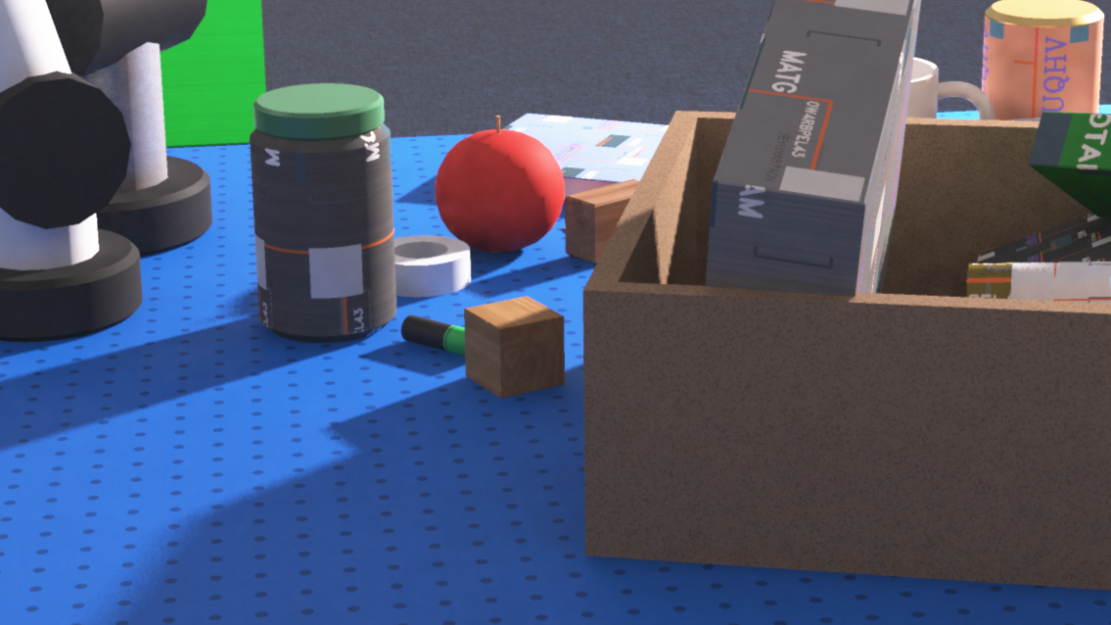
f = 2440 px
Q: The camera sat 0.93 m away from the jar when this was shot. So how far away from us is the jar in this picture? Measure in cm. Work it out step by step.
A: Distance = 93.0 cm (as stated)
Answer: 93.0 cm
